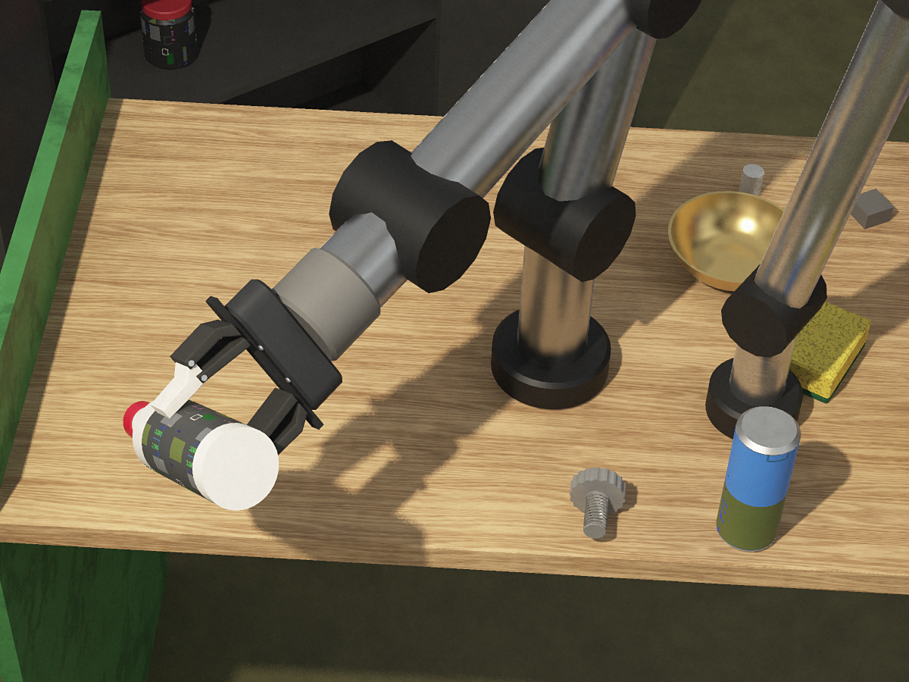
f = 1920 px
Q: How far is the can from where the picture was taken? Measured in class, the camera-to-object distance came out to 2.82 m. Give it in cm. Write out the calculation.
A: Depth = 282.0 cm (given)
No estimate is needed, so the answer is 282.0 cm.
